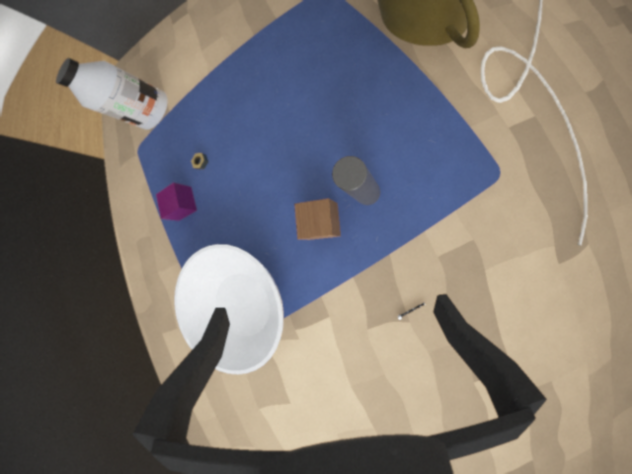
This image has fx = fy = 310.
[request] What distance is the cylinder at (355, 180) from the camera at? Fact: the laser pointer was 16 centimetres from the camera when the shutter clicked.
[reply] About 18.1 centimetres.
